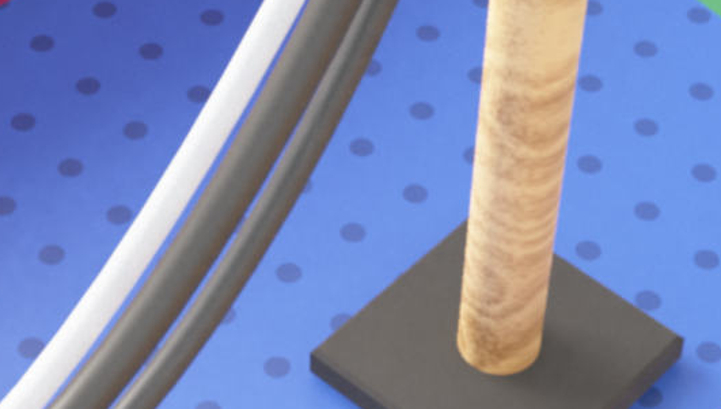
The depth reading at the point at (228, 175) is 63.2 cm.
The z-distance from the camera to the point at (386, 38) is 97.5 cm.
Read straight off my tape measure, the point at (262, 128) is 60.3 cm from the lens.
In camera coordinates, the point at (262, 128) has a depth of 60.3 cm.
